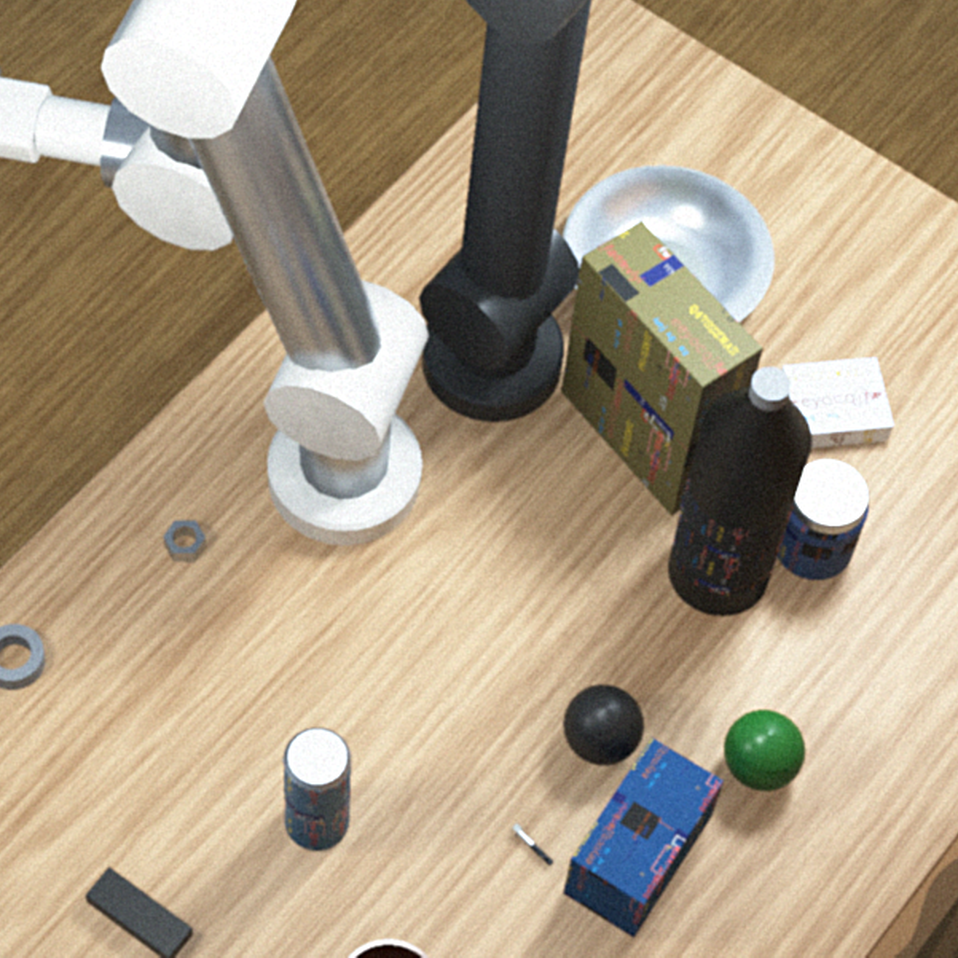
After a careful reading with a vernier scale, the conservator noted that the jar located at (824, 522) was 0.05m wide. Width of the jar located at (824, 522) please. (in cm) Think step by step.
Physical size ~ 5.0 cm (given)
There's nothing to calculate: the width is 5.0 cm.
